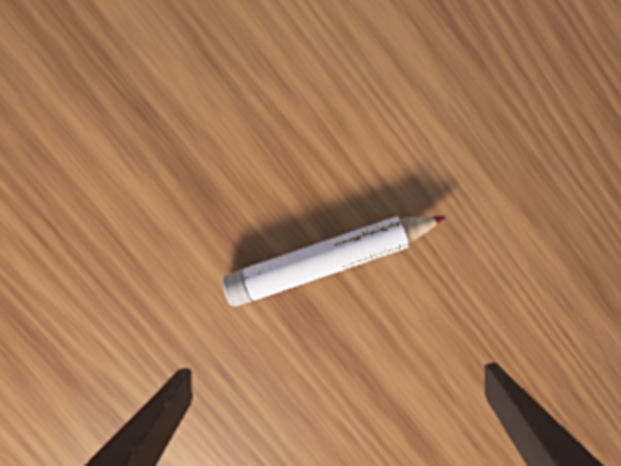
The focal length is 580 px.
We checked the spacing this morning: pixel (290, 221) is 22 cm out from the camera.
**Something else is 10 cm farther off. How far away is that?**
32 cm

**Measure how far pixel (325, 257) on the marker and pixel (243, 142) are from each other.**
5.2 cm

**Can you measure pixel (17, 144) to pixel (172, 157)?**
5.6 cm

